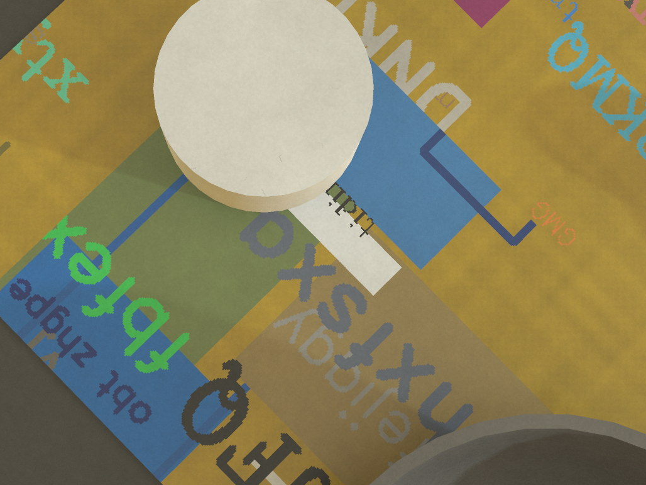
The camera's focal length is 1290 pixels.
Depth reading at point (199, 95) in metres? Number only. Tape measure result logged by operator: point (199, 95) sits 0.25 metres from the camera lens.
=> 0.25
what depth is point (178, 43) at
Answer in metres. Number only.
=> 0.251
